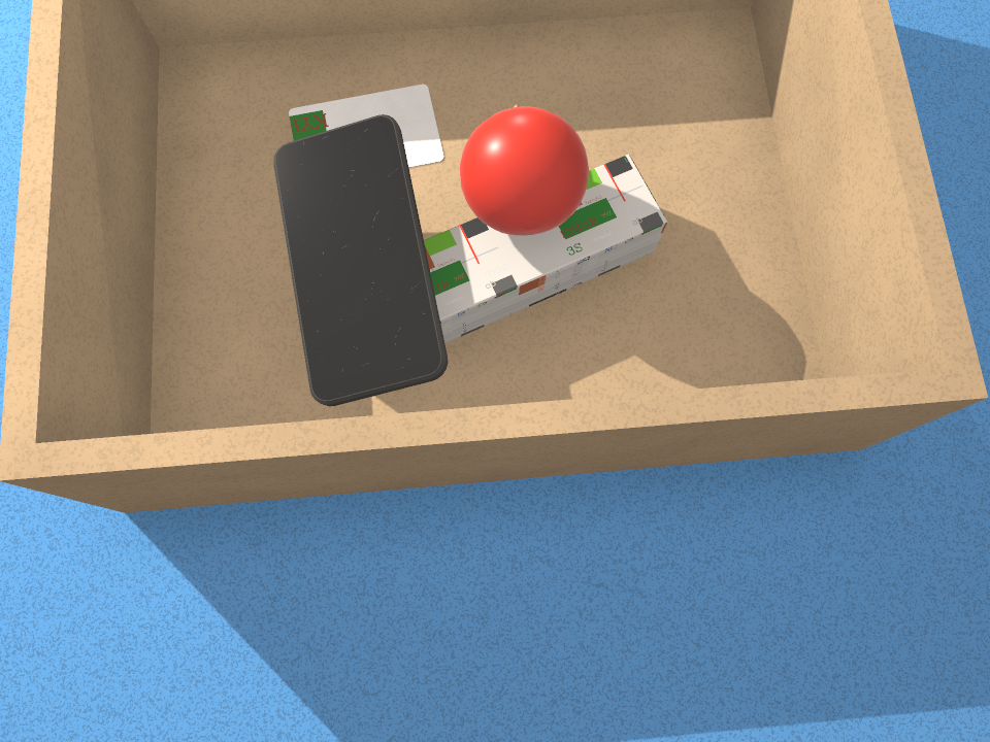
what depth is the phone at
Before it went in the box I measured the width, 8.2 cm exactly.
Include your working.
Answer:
Real span ≈ 8.2 cm, as given
Edge pixels: (291, 273), (423, 246)
Apparent span = √((423 − 291)² + (273 − 246)²) = 135 px
Focal length ≈ 840 px
Distance = focal length × real span ÷ apparent span = 840 × 8.2 ÷ 135 = 51.0 cm
